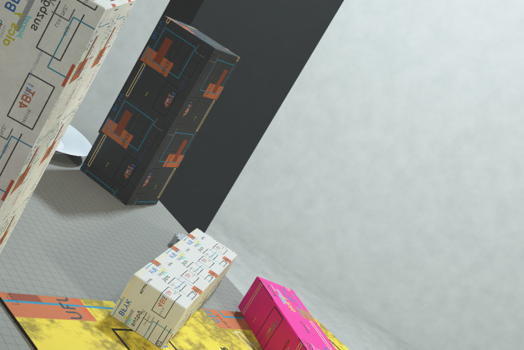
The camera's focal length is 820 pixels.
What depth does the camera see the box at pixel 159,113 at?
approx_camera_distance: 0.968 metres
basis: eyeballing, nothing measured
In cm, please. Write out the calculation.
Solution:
Real size ≈ 20.1 cm
Edges: (111, 194), (203, 34)
Size in pixels = √((203 - 111)² + (194 - 34)²) = 185 px
Distance = focal length · real size / size in pixels = 820 · 20.1 / 185 = 89.1 cm
